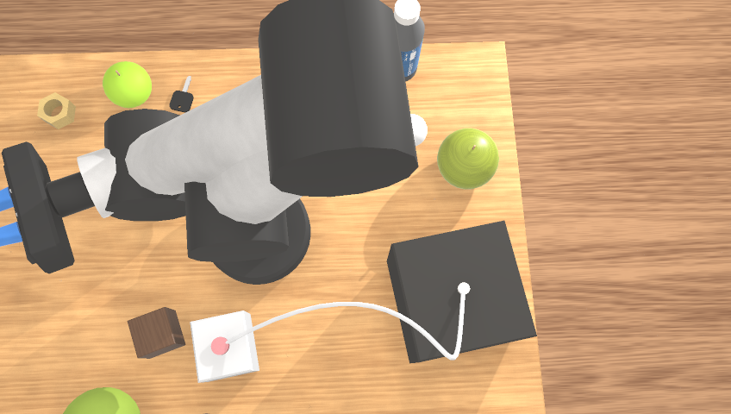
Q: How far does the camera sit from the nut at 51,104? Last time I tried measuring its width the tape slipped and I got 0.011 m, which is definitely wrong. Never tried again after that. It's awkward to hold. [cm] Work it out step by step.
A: True size ~ 5.0 cm
Edges: (39, 100), (73, 120)
Size in pixels = sqrt((73 - 39)**2 + (120 - 100)**2) = 39 px
Focal length ~ 590 px
Depth = focal length * true size / size in pixels = 590 * 5.0 / 39 = 75.6 cm
